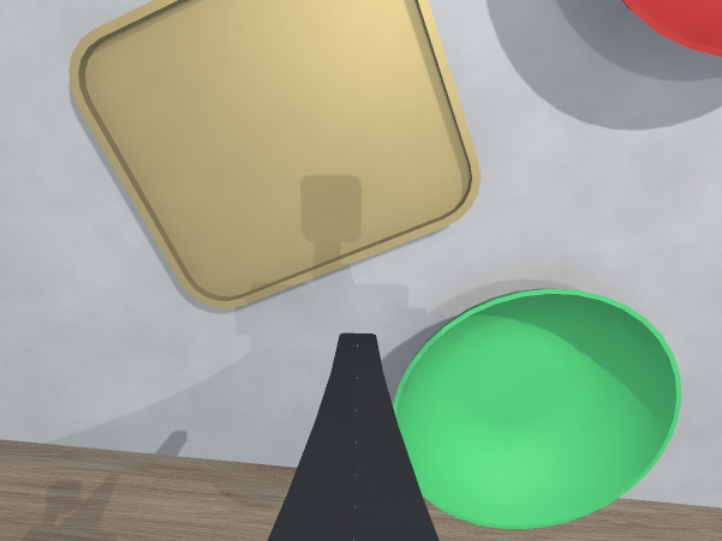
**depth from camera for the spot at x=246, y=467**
roughly 119.3 cm

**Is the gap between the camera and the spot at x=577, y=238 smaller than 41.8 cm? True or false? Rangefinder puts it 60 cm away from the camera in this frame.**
false

